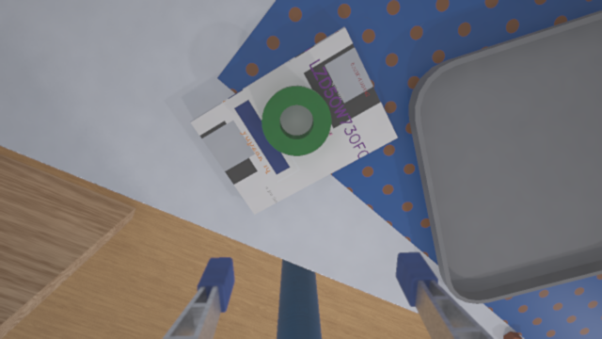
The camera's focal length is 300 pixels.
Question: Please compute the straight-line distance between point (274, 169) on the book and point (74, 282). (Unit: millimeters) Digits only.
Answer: 1647

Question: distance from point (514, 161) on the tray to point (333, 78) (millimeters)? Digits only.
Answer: 218

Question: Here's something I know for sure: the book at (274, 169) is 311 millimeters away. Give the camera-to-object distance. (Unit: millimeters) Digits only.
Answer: 311

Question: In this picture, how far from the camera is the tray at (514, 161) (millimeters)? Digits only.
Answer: 322

